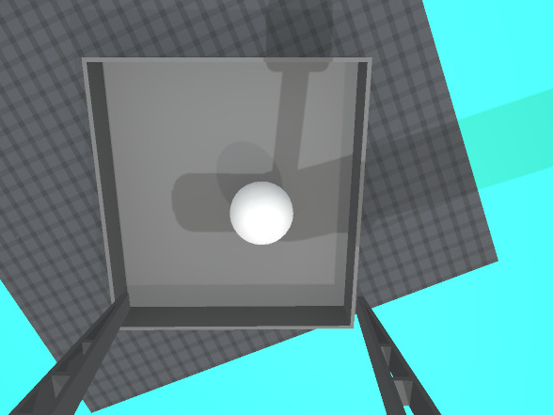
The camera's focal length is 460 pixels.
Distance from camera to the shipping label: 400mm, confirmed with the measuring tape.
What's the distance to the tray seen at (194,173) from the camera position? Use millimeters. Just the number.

300

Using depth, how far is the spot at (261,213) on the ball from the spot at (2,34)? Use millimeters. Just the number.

190

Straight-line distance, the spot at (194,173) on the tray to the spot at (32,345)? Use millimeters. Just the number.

185

